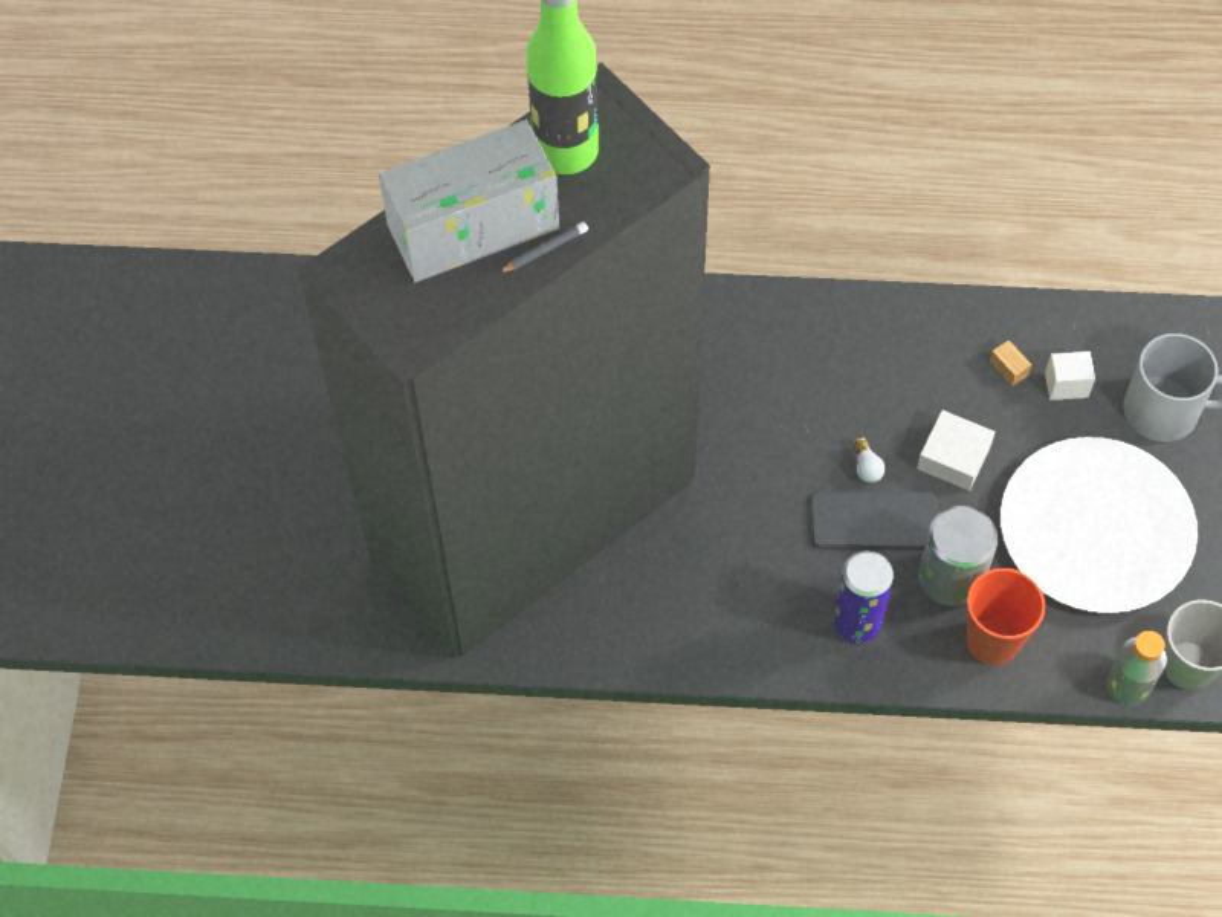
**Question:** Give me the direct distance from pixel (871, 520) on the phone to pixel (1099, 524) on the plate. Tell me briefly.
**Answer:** Looks like 0.26 metres.

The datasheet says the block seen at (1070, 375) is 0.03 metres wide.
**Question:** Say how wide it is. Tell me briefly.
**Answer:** 0.03 metres, as you mentioned.

